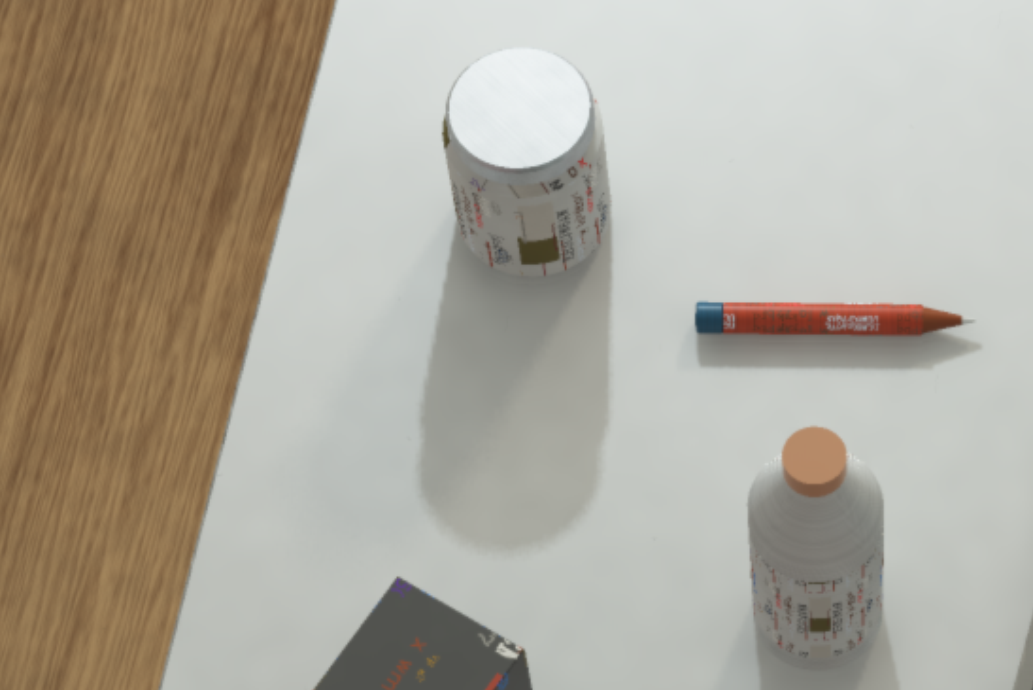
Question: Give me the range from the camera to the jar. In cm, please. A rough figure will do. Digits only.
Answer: 196

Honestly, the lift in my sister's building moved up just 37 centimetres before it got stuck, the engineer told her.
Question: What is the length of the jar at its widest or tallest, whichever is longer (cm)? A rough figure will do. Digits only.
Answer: 12

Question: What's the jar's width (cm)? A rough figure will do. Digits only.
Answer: 8

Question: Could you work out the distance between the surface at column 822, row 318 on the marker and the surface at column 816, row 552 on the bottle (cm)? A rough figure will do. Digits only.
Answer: 22

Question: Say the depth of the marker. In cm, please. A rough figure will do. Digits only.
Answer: 203

